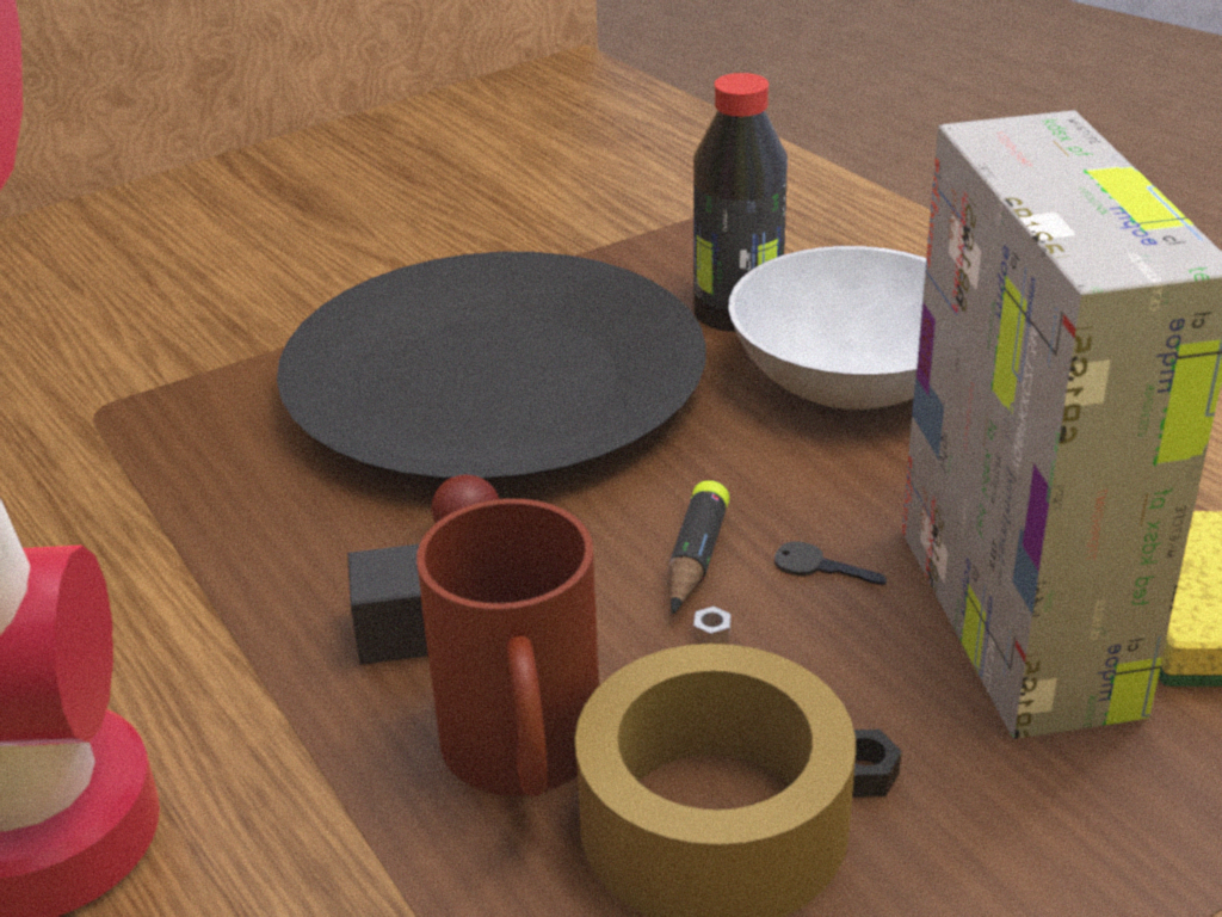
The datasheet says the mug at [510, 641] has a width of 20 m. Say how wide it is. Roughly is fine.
It looks closer to 0.07 m, so I'd double-check that 20 m.

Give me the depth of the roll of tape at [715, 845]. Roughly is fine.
Roughly 0.6 m.

